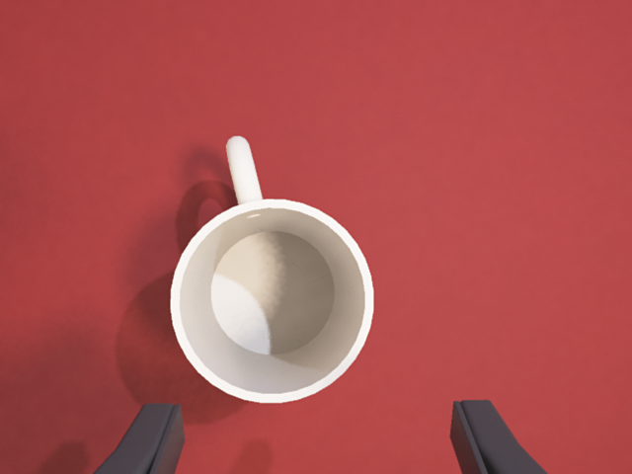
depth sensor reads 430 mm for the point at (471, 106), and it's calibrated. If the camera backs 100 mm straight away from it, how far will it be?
530 mm.

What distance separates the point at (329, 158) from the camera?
417 mm.

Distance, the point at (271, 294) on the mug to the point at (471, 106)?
222 mm.

